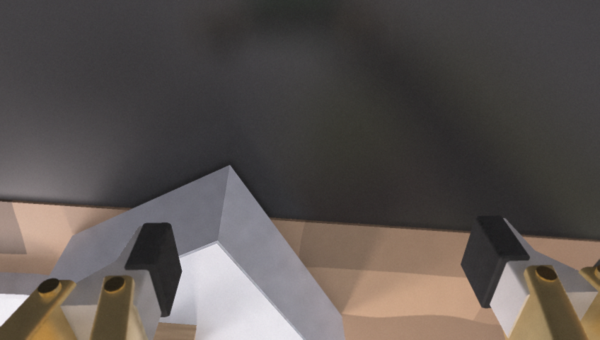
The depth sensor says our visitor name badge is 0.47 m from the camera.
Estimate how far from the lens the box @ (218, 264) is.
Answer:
About 0.175 m
